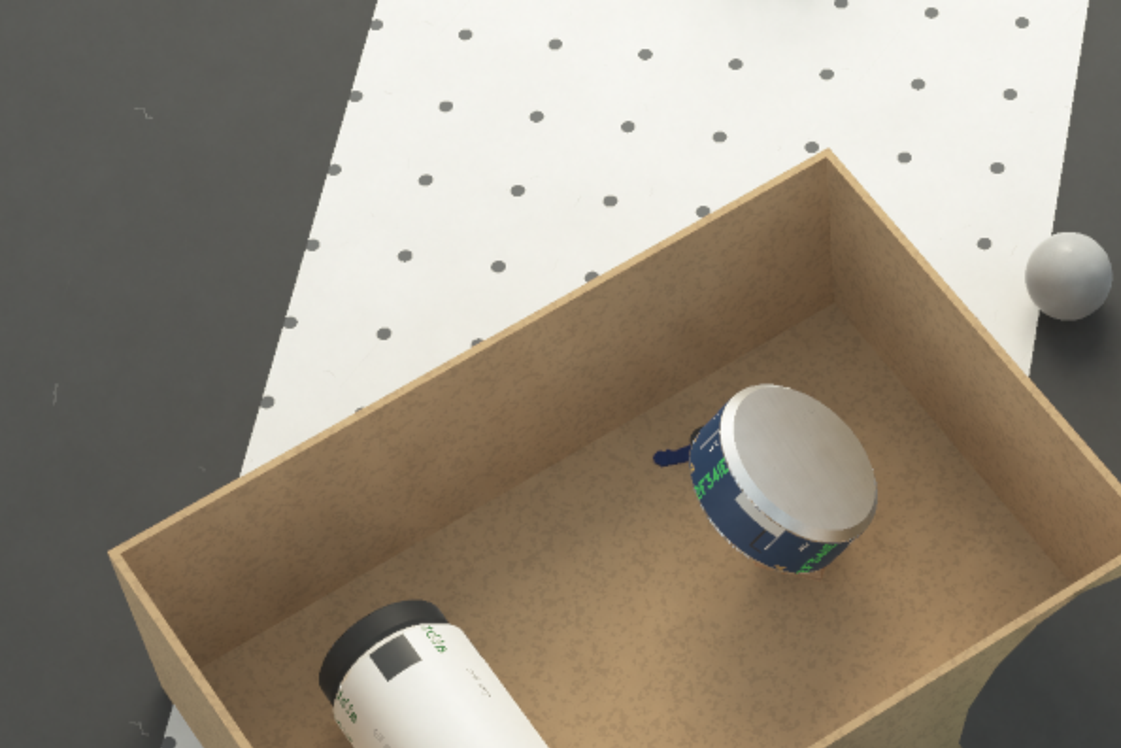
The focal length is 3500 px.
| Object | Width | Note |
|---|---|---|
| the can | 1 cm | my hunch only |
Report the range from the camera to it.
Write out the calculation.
True span ≈ 8.3 cm
Edges: (717, 413), (847, 544)
Span in the image = √((847 - 717)² + (544 - 413)²) = 185 px
Distance = focal length × true span / span in the image = 3500 × 8.3 / 185 = 157.0 cm
